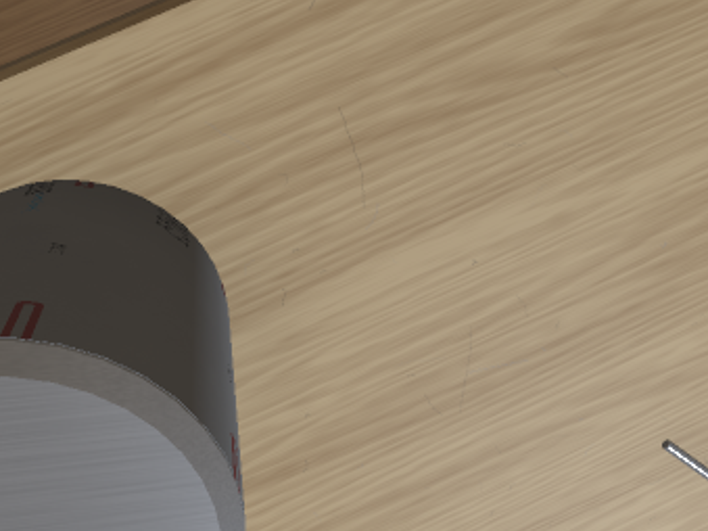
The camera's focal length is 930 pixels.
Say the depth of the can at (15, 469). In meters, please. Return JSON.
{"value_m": 0.147}
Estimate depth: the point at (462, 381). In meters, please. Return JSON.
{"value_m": 0.278}
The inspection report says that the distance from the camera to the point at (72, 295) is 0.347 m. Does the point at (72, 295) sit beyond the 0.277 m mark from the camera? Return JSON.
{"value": true}
